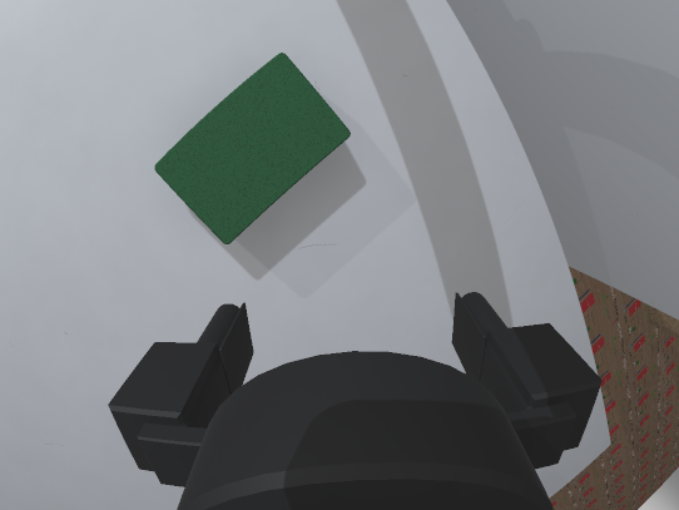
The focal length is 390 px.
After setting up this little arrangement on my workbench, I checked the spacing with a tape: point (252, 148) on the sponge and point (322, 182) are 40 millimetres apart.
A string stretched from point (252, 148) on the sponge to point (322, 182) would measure 40 millimetres.
